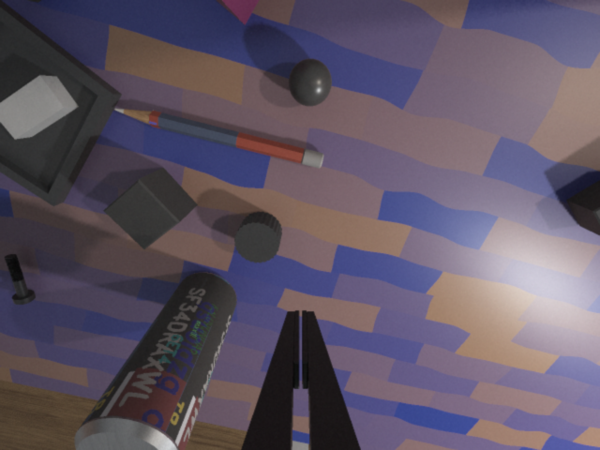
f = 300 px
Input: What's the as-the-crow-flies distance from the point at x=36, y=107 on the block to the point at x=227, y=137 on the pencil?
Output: 0.124 metres
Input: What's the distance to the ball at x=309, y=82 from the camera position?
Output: 0.173 metres
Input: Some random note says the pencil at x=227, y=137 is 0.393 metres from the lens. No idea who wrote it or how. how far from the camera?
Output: 0.203 metres
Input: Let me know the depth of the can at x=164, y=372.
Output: 0.165 metres
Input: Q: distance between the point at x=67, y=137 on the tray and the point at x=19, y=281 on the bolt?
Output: 0.143 metres
